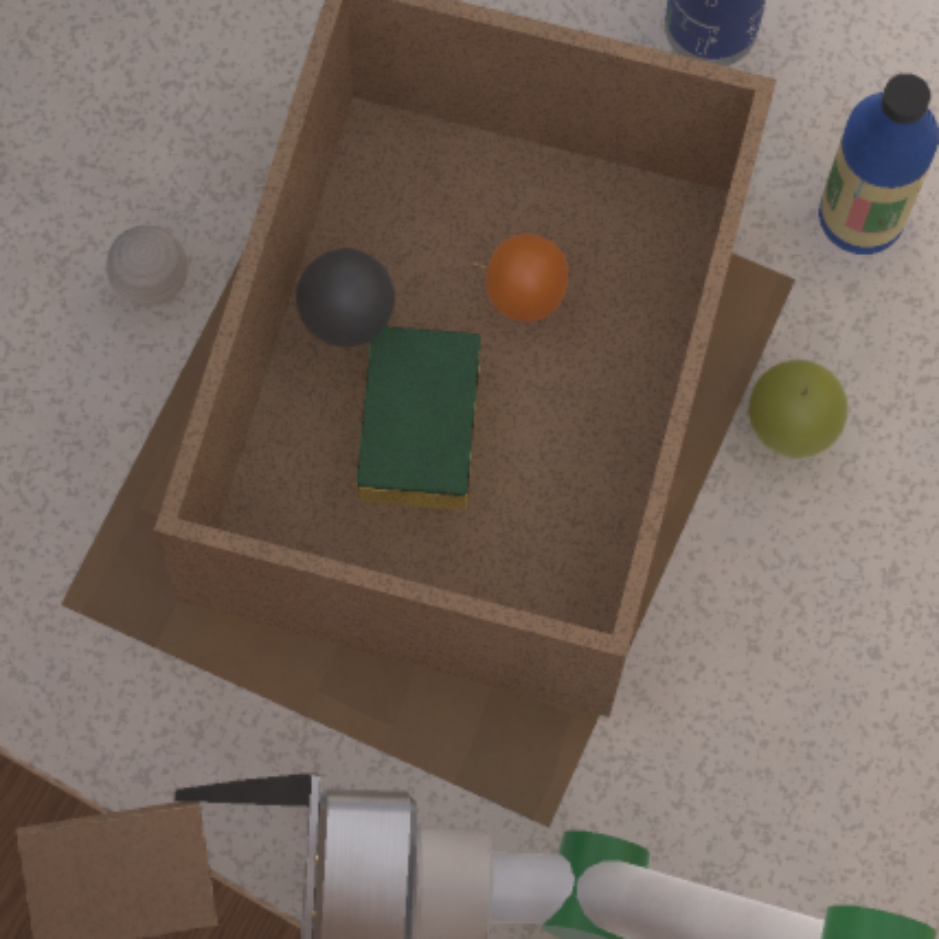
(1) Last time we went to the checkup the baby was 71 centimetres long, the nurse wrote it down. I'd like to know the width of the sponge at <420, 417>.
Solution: 7 centimetres
